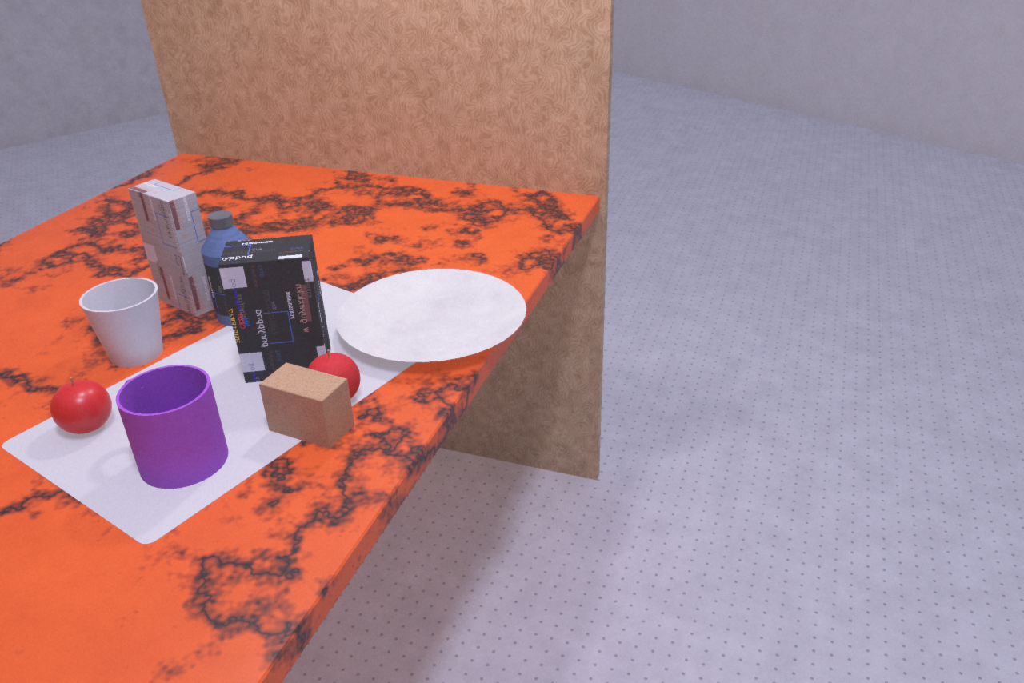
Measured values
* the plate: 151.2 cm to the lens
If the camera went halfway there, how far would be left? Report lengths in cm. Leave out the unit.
75.6
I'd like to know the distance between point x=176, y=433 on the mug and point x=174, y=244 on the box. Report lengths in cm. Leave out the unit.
50
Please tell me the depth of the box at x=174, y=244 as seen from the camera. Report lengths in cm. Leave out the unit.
147.9
